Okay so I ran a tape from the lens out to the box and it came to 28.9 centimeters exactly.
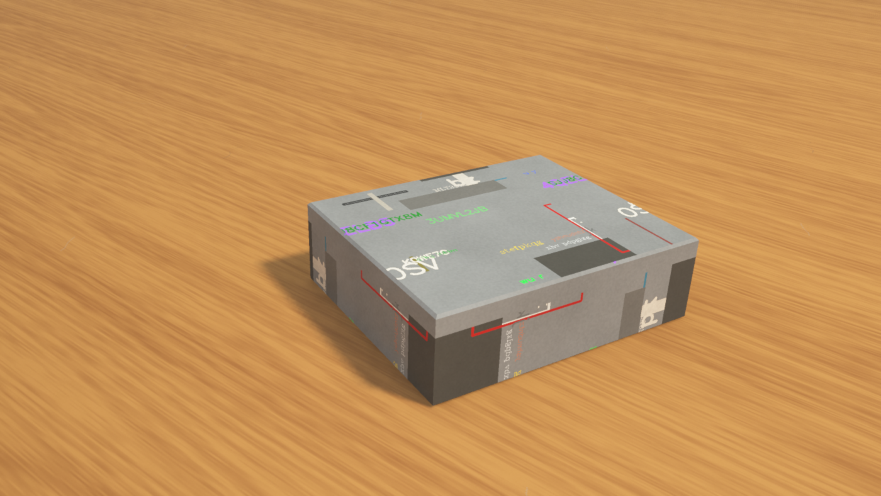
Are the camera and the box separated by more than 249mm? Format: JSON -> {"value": true}
